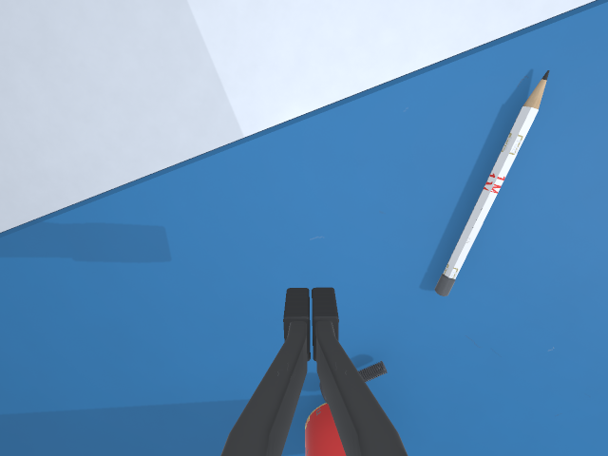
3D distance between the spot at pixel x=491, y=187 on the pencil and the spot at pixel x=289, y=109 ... 756 mm.
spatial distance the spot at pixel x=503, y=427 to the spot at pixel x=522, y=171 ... 185 mm.
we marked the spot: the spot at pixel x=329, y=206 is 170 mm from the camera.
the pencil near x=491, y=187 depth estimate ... 162 mm.
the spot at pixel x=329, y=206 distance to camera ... 170 mm.
